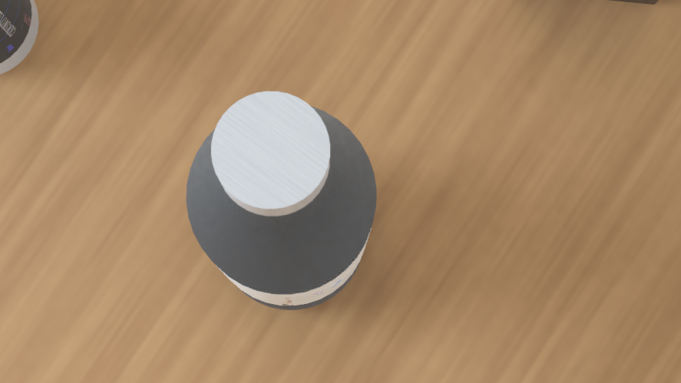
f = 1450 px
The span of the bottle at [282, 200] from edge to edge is 60 mm.
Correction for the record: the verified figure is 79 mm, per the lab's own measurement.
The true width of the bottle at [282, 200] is 79 mm.
